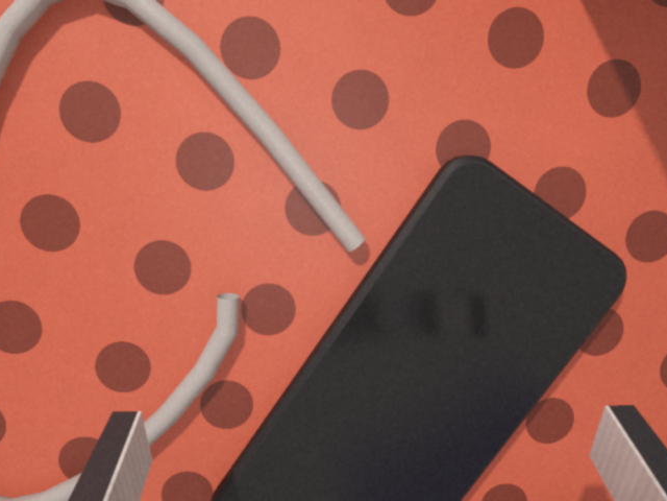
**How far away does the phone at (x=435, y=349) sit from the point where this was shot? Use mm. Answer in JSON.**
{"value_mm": 162}

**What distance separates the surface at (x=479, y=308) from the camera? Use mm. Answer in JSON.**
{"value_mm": 161}

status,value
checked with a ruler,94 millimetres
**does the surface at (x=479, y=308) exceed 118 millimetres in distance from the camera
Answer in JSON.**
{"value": false}

